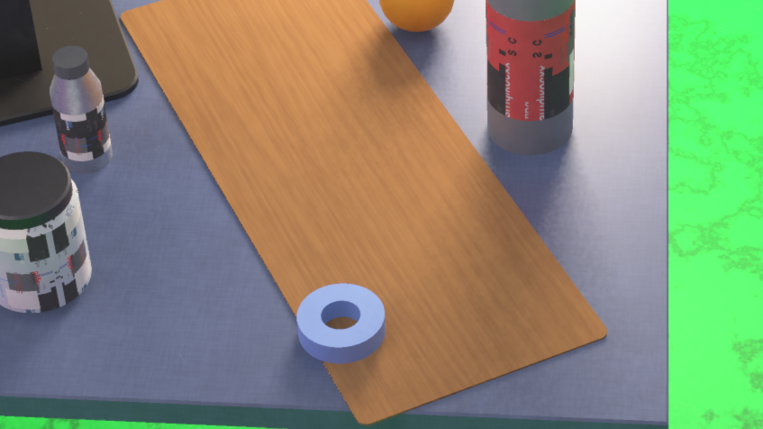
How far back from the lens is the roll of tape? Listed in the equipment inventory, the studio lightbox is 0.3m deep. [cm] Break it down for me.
Real size ~ 7.0 cm
Endpoints: (297, 327), (384, 319)
Size in the image = sqrt((384 - 297)**2 + (327 - 319)**2) = 87 px
Focal length ~ 2230 px
Distance = focal length * real size / size in the image = 2230 * 7.0 / 87 = 179.4 cm
